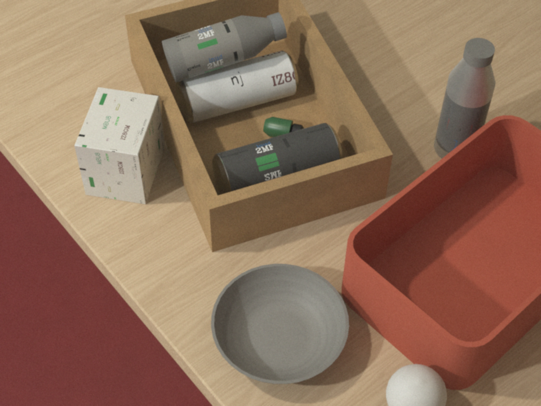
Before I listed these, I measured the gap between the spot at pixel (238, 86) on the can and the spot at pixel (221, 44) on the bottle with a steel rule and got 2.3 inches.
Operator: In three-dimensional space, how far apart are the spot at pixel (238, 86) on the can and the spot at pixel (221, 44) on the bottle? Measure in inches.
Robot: 2.3 inches
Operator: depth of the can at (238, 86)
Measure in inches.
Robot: 46.5 inches
